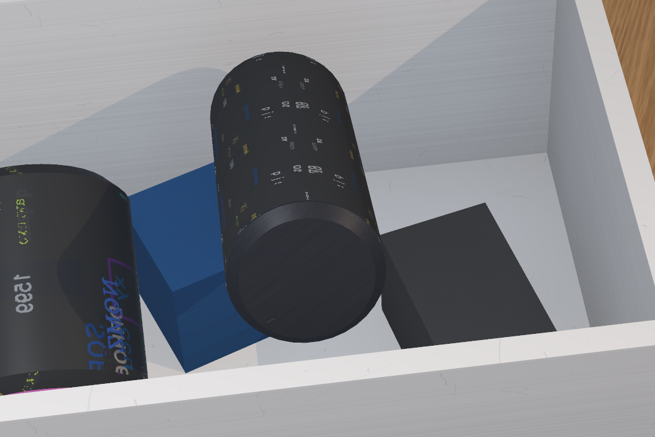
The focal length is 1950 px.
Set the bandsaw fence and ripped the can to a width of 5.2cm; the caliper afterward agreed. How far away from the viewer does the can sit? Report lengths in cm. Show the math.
True span ≈ 5.2 cm (from the question)
Edge pixels: (218, 204), (368, 189)
Span in pixels = sqrt((368 - 218)^2 + (204 - 189)^2) = 151 px
Depth = focal length * true span / span in pixels = 1950 * 5.2 / 151 = 67.2 cm
